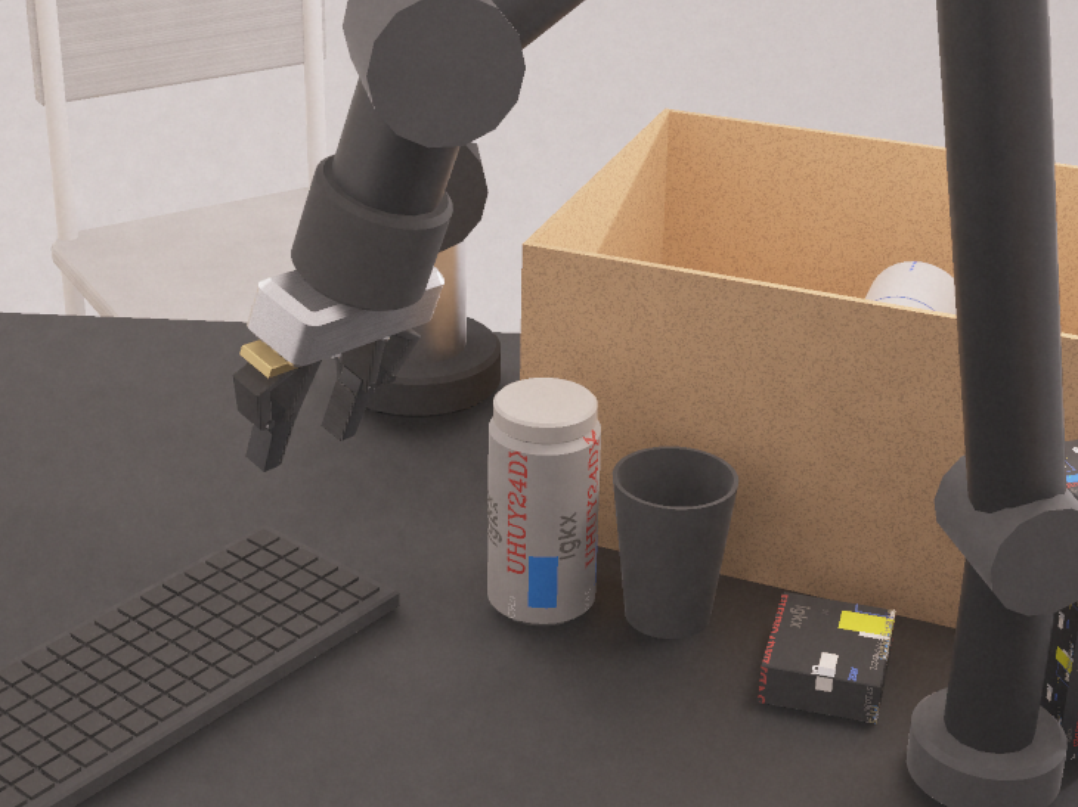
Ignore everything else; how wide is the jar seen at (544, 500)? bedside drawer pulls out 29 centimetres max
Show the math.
Depth ~ 121.4 cm
Edge pixels: (489, 500), (597, 502)
Size in the image = sqrt((597 - 489)**2 + (502 - 500)**2) = 108 px
Focal length ~ 1900 px
Actual size = depth * size in the image / focal length = 121.4 * 108 / 1900 = 6.9 cm
